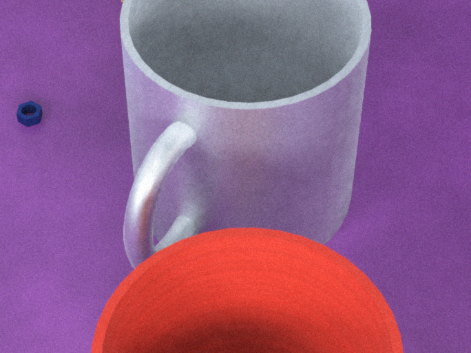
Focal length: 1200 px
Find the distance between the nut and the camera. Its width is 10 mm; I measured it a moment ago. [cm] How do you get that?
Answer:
Physical size: about 1.0 cm, as given
Opposite edges: (17, 117), (41, 110)
Apparent size = sqrt((41 - 17)^2 + (117 - 110)^2) = 25 px
Depth = focal length * physical size / apparent size = 1200 * 1.0 / 25 = 48.0 cm
